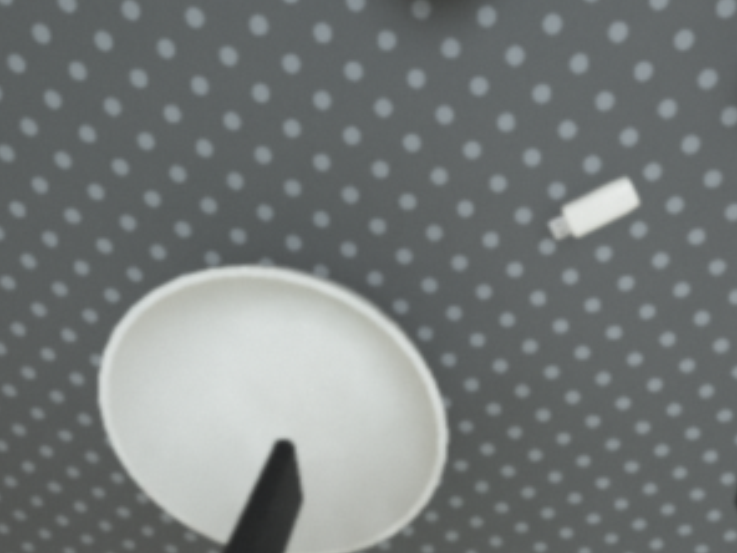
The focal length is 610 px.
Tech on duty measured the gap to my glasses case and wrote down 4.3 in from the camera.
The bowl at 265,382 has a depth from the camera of 11 in.
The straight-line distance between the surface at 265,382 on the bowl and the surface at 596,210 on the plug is 6 in.
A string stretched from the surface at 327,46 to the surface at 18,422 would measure 9 in.
